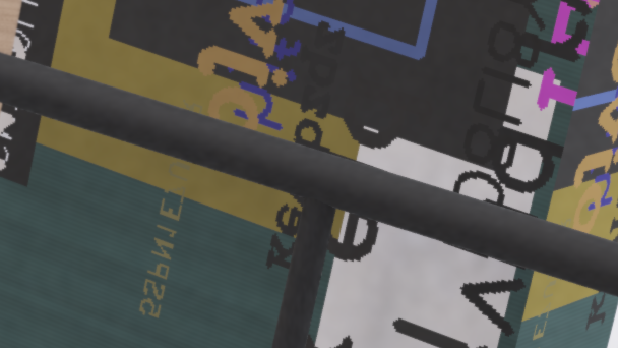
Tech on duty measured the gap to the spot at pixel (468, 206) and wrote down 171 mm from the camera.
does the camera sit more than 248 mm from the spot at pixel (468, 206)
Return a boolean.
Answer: false
